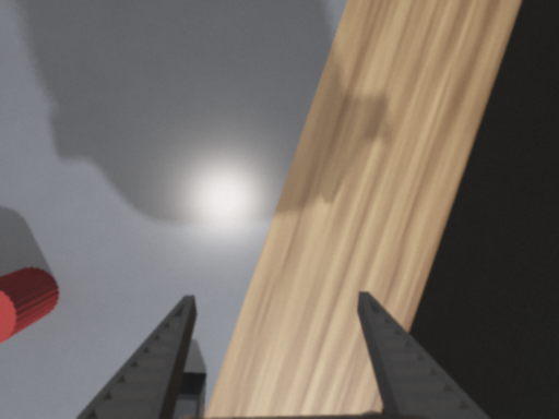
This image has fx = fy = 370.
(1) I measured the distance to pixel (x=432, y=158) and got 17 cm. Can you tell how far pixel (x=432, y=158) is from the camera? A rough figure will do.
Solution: 17 cm
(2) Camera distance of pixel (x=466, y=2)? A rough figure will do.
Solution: approx. 17 cm
